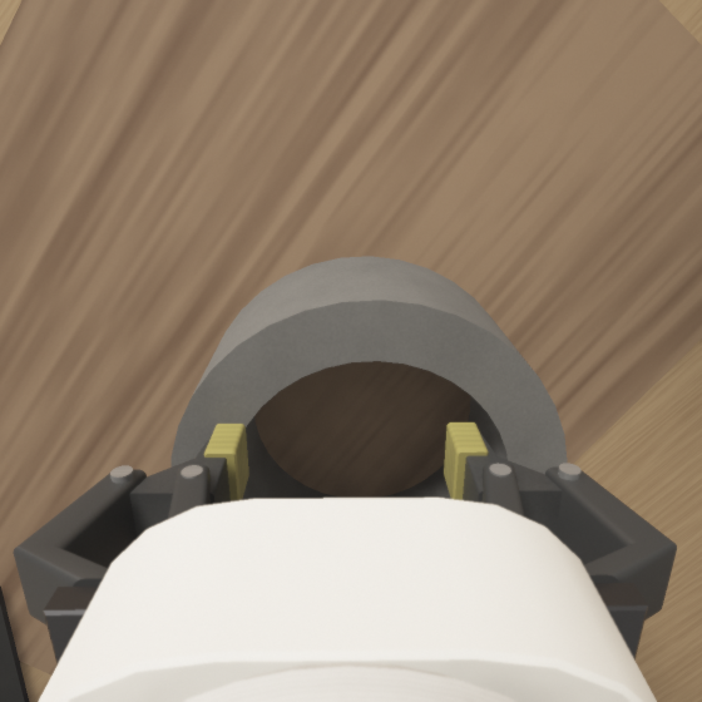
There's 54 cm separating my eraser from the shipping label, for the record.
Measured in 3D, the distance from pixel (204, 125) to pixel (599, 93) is 11 cm.
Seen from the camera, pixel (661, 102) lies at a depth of 17 cm.
